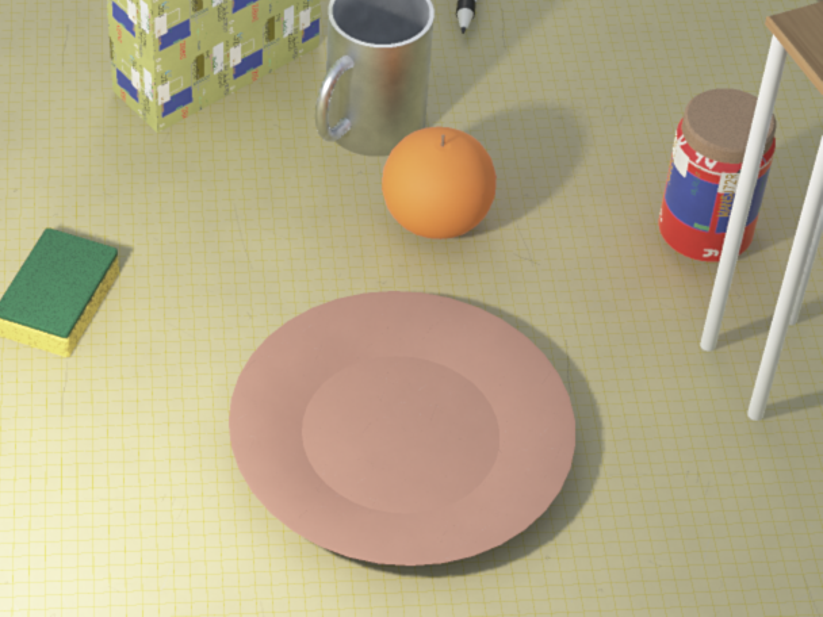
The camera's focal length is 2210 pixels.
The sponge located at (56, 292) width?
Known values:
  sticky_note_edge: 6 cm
Approximately 6 cm.
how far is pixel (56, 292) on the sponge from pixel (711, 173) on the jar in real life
Approximately 47 cm.
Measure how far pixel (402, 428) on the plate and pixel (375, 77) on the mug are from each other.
Approximately 28 cm.
